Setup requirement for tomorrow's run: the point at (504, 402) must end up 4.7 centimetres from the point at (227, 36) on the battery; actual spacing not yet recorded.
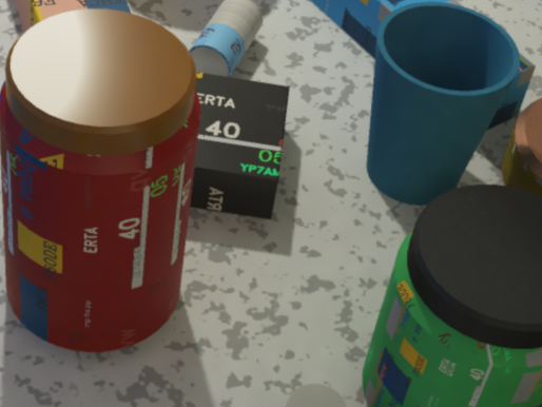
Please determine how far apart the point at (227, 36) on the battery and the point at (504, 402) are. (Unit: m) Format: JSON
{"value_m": 0.275}

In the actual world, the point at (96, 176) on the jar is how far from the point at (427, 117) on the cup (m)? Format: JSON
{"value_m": 0.187}

